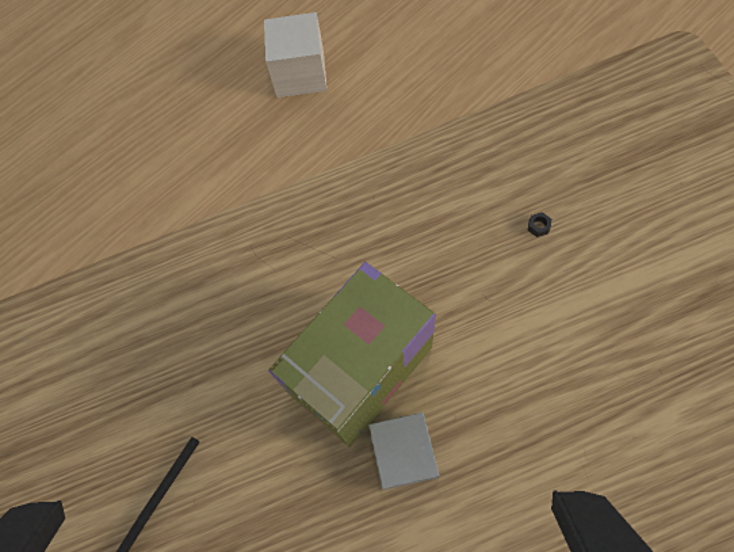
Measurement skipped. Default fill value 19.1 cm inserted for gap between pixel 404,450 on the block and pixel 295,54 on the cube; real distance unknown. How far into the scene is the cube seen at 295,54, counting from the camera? 40.9 cm.
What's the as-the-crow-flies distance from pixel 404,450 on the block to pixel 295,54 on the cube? 26.5 cm.
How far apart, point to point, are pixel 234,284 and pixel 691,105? 32.5 cm.
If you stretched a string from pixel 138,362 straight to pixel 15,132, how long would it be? 21.6 cm.
